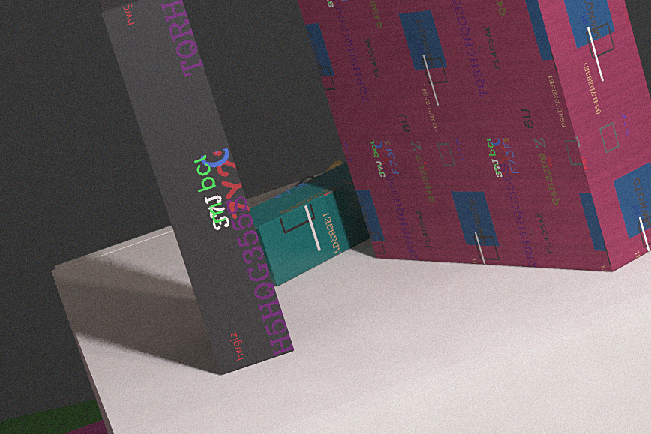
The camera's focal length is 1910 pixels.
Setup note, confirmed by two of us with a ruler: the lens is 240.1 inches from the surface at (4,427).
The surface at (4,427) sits 240.1 inches from the camera.
